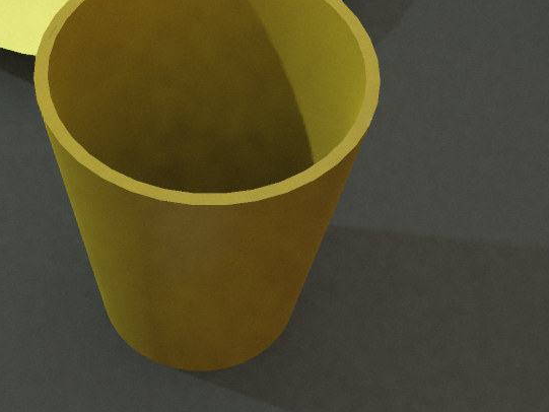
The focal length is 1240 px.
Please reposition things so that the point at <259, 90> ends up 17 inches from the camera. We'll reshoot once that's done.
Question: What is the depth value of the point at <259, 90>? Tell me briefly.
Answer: Close to 12.6 inches.

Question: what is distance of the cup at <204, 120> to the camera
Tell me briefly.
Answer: Looks like 13 inches.

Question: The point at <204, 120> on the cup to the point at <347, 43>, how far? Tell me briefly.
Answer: Around 2.3 inches, point to point.

